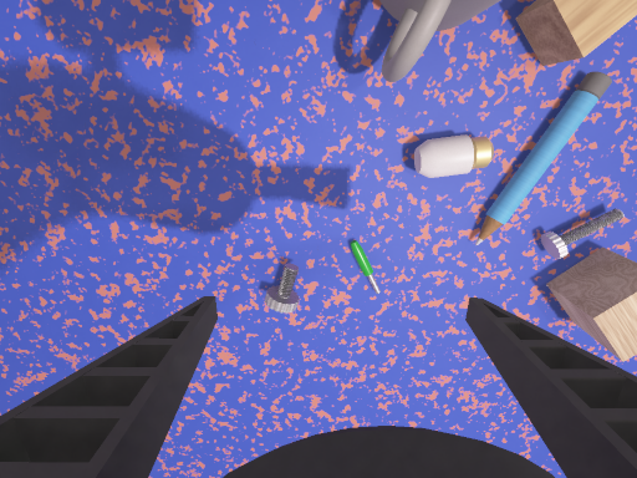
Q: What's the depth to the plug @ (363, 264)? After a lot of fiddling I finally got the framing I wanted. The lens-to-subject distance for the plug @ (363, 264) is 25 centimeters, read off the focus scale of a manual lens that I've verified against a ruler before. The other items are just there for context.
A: Depth: 25 centimeters.
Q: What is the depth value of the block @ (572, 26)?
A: It's 17.5 centimeters away.
